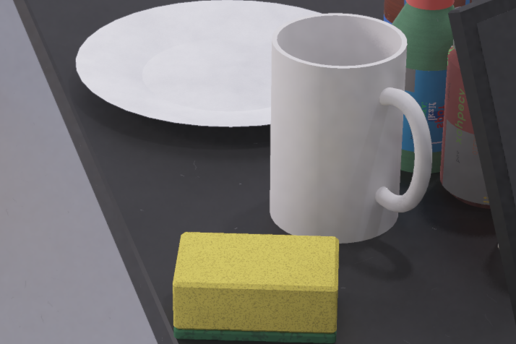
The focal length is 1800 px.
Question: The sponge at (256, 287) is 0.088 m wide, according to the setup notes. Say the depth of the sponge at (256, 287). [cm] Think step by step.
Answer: Actual span: about 8.8 cm (given)
Edges: (172, 285), (337, 290)
Span in pixels = sqrt((337 - 172)^2 + (290 - 285)^2) = 165 px
Depth = focal length * actual span / span in pixels = 1800 * 8.8 / 165 = 96.0 cm
